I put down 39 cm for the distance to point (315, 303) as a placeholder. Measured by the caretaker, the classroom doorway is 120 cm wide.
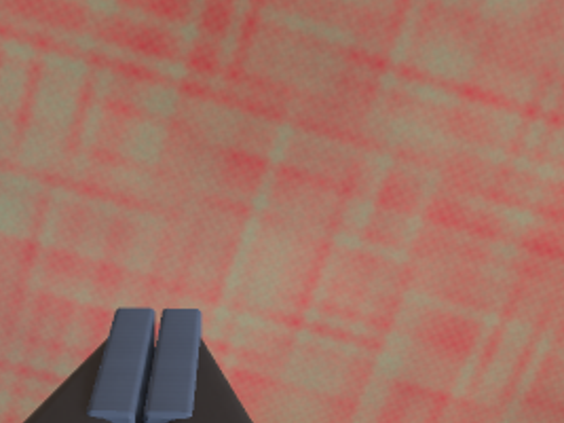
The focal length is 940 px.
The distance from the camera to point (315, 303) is 18 cm.
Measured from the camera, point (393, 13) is 16 cm away.
